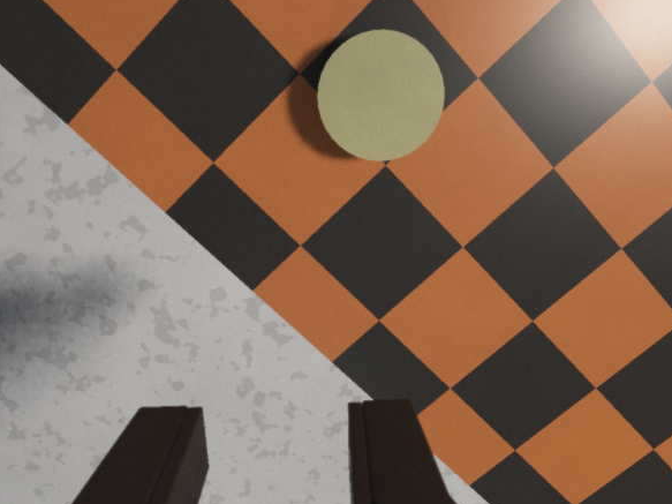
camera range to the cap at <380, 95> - 18 centimetres
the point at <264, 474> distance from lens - 24 centimetres
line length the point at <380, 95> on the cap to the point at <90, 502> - 14 centimetres
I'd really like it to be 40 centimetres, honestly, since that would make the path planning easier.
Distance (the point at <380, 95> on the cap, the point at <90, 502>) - 14 centimetres
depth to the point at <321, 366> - 23 centimetres
